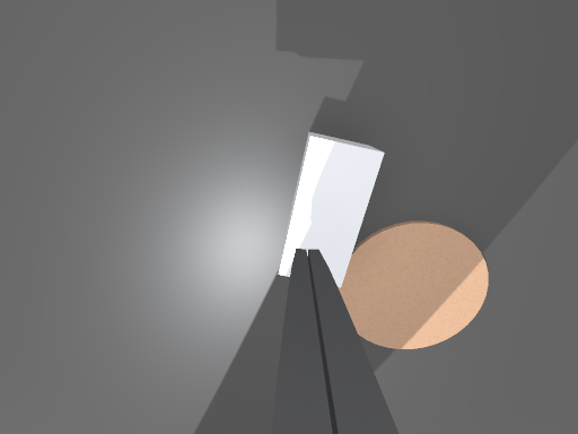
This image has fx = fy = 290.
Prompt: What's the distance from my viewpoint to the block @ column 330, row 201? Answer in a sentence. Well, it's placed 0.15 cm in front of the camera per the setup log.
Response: Roughly 0.15 m. The 0.15 cm figure must have the wrong number or unit.

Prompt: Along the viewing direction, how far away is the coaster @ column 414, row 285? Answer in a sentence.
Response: I'd say 0.2 m.

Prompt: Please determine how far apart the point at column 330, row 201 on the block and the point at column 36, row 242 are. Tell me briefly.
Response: Around 0.212 m, point to point.

